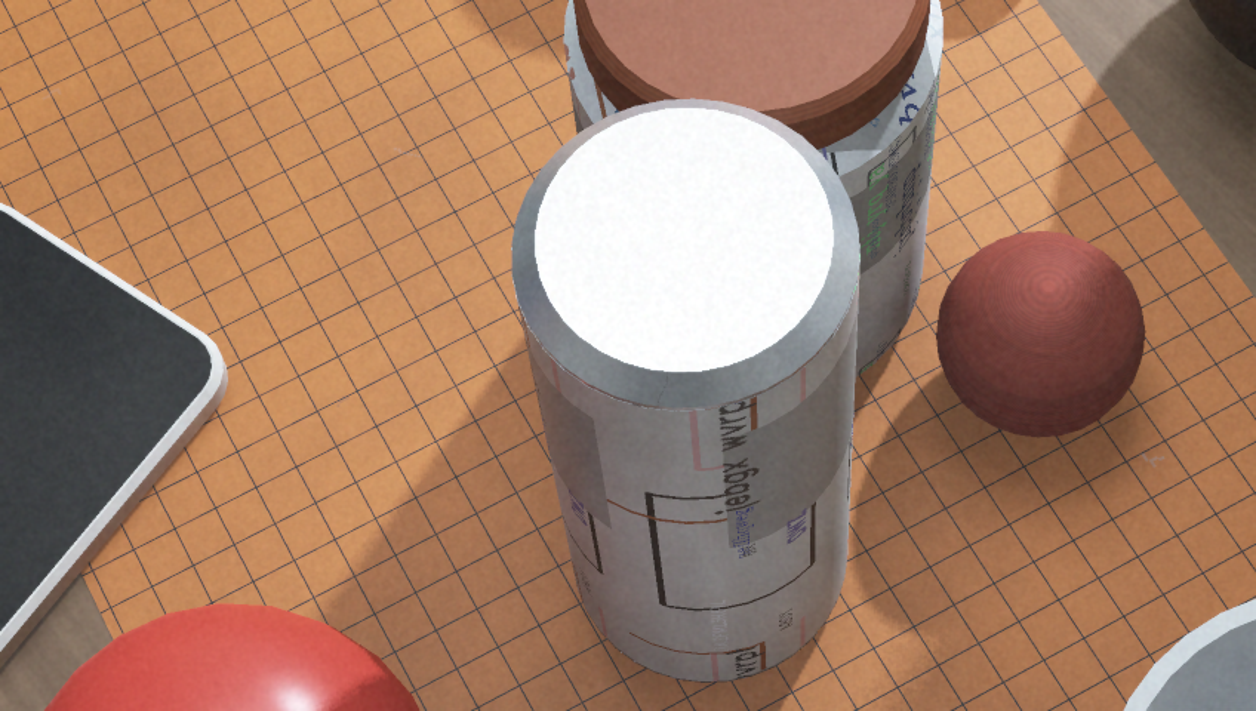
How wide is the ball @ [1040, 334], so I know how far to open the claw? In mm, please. 39 mm.
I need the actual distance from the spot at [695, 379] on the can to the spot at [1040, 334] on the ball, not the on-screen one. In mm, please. 125 mm.
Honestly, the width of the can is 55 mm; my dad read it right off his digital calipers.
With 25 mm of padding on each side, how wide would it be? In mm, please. 105 mm.
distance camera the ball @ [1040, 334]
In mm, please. 544 mm.
